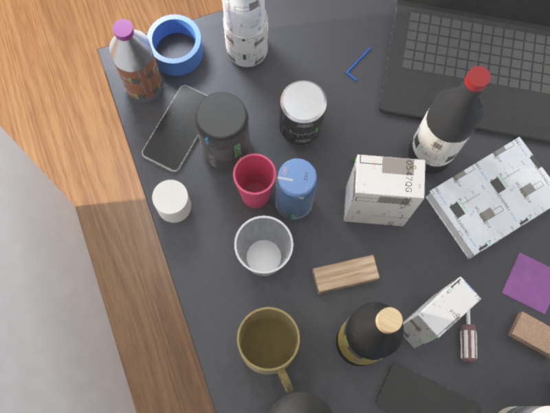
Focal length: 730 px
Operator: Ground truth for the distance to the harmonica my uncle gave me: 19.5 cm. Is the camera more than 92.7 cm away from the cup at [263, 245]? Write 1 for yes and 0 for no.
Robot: 1
